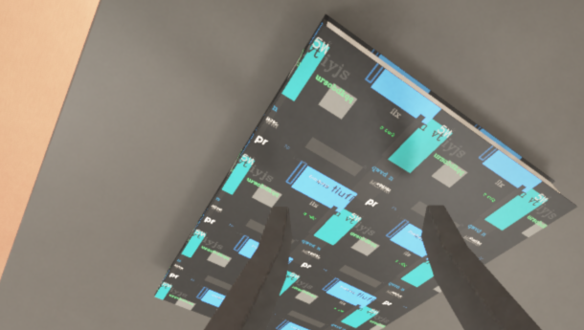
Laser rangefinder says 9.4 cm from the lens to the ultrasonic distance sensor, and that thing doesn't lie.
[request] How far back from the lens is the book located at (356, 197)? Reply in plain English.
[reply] The camera is separated from the book located at (356, 197) by 17.8 cm.
